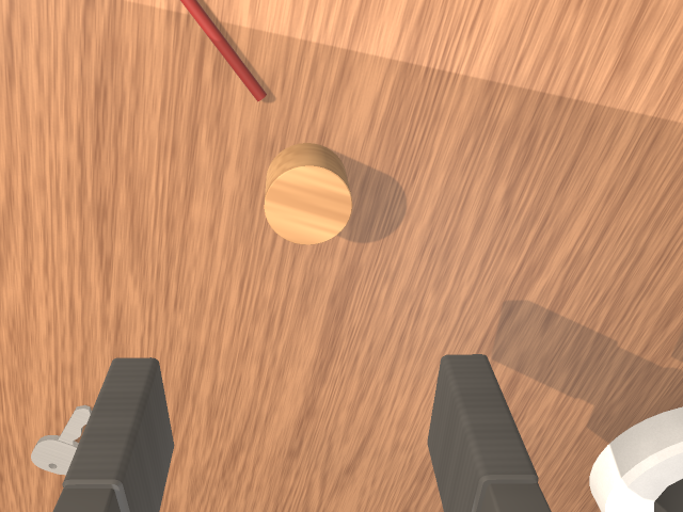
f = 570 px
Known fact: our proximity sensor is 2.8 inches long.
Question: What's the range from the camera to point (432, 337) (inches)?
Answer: 9.8 inches

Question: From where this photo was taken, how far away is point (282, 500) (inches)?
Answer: 11.8 inches

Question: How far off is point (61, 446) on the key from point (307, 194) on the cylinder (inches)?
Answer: 7.2 inches

